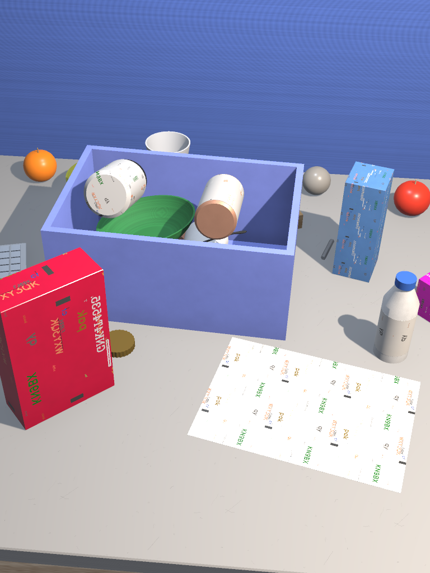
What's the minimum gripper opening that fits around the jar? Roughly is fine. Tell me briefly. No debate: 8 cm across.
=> For the jar, the width is 8 cm.
